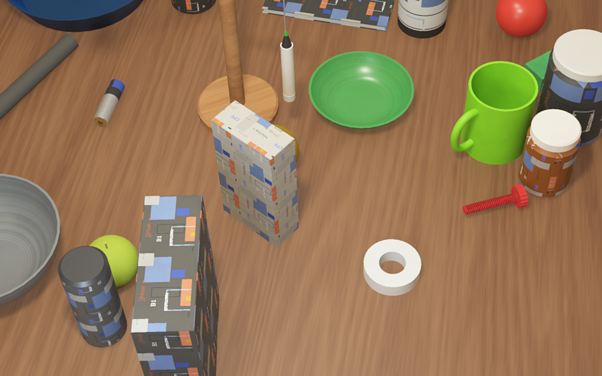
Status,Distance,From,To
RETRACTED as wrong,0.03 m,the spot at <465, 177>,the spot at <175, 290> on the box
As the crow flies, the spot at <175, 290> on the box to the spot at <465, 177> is 0.476 m.
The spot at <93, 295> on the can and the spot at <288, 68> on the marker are 0.369 m apart.
